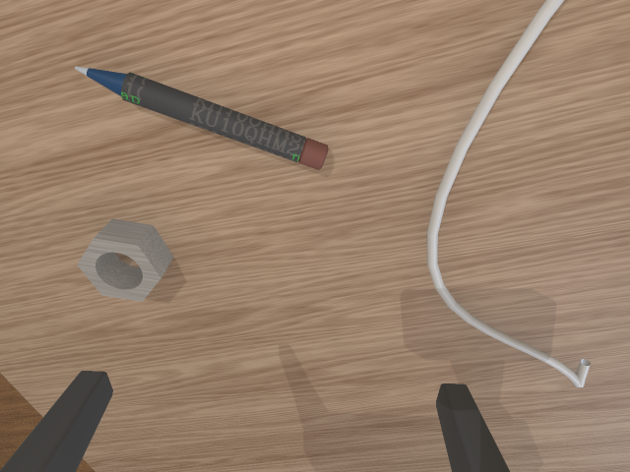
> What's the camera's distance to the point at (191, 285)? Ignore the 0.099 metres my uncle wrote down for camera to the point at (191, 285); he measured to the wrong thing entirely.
0.244 metres.
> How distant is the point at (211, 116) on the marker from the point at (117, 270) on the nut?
0.112 metres.
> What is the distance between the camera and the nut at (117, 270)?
0.229 metres.
